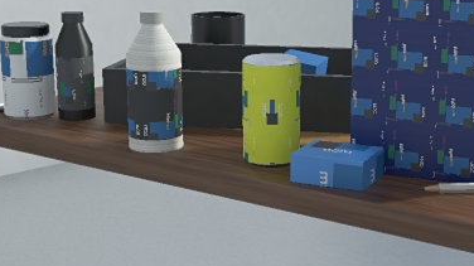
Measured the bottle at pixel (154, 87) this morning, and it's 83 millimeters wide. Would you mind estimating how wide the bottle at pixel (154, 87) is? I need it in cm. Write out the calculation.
Physical size = 8.3 cm, as given
So the width is 8.3 cm.
